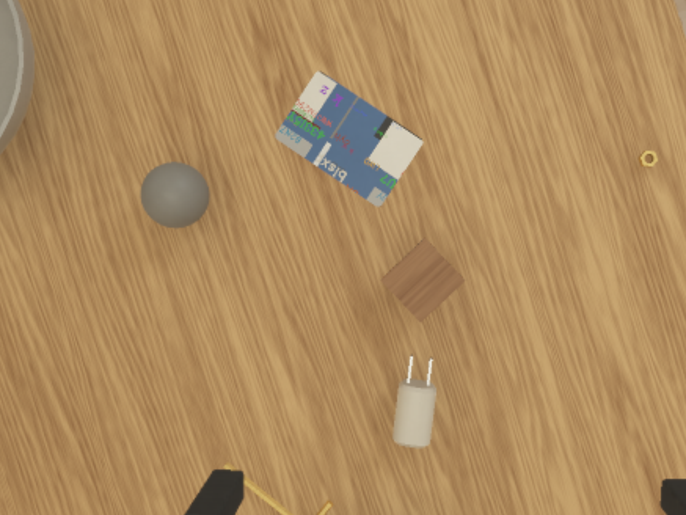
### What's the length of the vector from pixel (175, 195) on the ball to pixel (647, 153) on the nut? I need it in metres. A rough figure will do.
0.3 m

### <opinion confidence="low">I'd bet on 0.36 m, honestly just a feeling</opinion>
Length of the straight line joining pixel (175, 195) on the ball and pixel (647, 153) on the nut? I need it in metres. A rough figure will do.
0.3 m

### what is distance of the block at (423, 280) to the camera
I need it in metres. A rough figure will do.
0.4 m

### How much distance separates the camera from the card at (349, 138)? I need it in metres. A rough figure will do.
0.43 m

